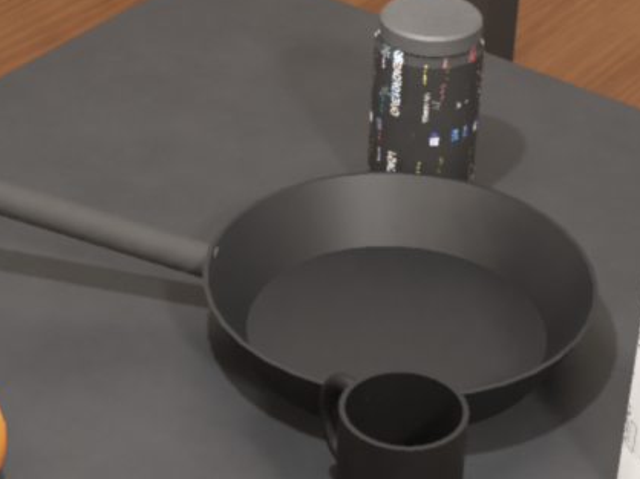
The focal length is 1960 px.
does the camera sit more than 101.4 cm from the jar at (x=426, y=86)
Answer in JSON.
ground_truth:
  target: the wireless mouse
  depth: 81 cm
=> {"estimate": true}
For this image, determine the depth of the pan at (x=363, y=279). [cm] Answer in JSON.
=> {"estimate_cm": 125.8}
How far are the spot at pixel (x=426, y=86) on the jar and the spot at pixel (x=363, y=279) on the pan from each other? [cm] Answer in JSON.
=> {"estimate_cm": 13.1}
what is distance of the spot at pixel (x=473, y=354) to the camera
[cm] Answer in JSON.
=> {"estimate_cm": 119.5}
